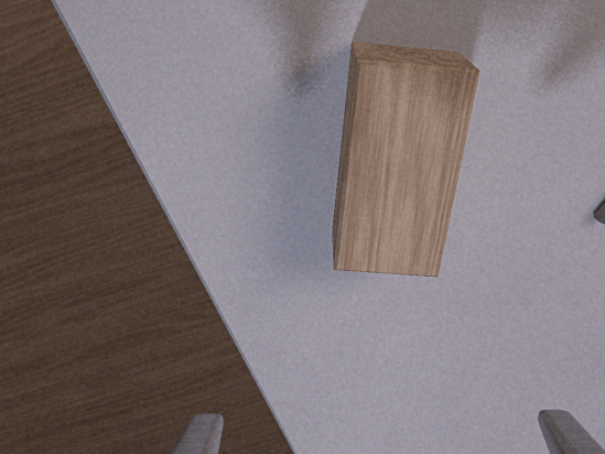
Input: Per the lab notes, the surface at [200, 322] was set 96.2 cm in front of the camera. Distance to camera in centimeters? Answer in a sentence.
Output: The surface at [200, 322] has a depth from the camera of 96.2 cm.
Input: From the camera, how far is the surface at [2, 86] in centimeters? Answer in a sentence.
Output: Along the camera's viewing axis, the surface at [2, 86] is 79.4 cm out.
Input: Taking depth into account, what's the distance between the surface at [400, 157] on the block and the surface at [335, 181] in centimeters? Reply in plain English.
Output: Straight-line distance, the surface at [400, 157] on the block to the surface at [335, 181]: 3 cm.
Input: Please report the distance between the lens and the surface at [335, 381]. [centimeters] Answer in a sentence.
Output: Measured from the camera, the surface at [335, 381] is 18.1 cm away.
